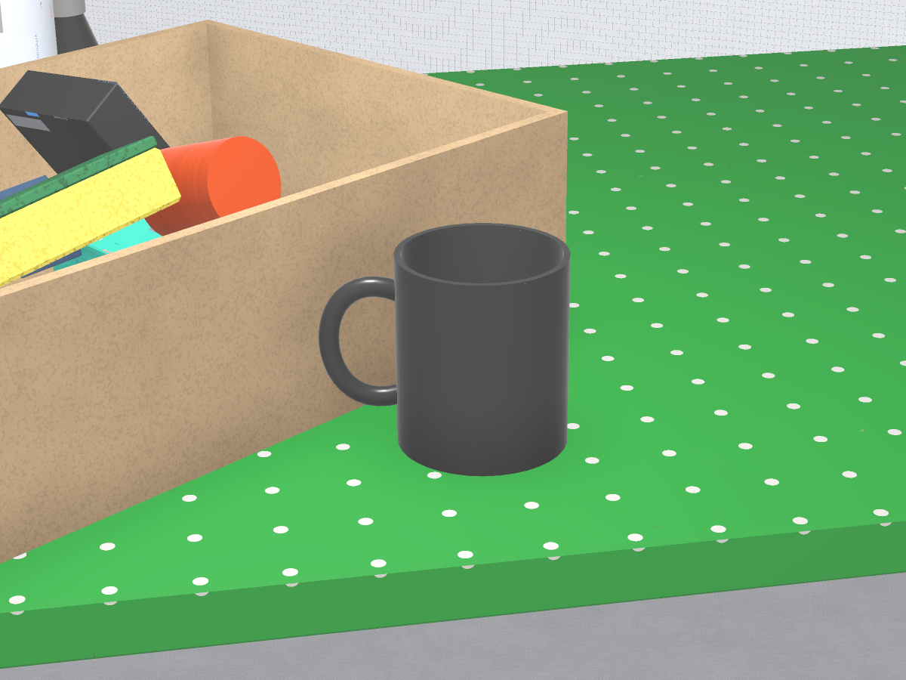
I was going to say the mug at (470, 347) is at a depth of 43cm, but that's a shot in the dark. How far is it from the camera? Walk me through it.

Real size ≈ 11.9 cm
Opposite edges: (318, 346), (567, 350)
Apparent size = √((567 - 318)² + (350 - 346)²) = 249 px
Focal length ≈ 1930 px
Depth = focal length · real size / apparent size = 1930 · 11.9 / 249 = 92.2 cm
